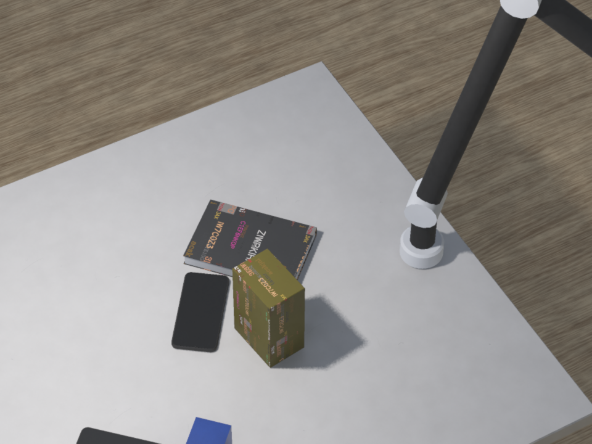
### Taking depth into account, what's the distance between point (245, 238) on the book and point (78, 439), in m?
My estimate is 0.45 m.

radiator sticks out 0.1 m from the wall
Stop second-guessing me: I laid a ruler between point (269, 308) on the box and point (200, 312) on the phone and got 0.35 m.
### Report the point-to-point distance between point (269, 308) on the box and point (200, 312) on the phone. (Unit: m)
0.35 m

